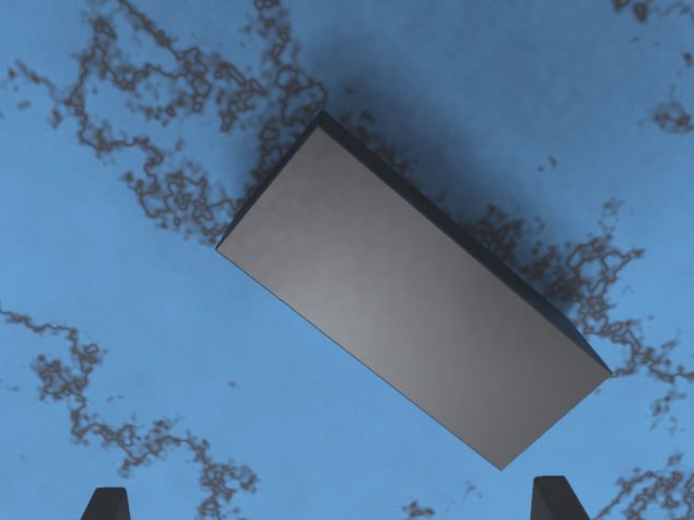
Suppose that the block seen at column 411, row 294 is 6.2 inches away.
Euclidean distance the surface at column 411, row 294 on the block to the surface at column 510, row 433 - 1.9 inches
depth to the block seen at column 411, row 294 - 6.2 inches
